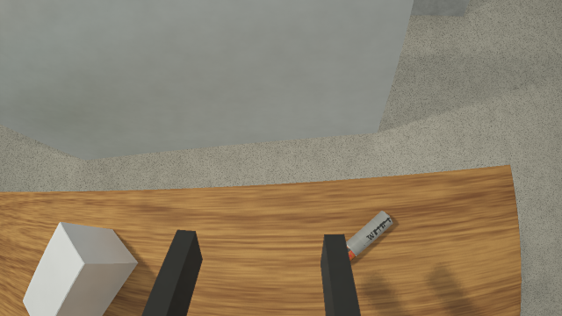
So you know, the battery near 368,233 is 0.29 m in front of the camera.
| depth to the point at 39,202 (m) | 0.42 |
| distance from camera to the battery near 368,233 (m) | 0.29 |
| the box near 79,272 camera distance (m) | 0.25 |
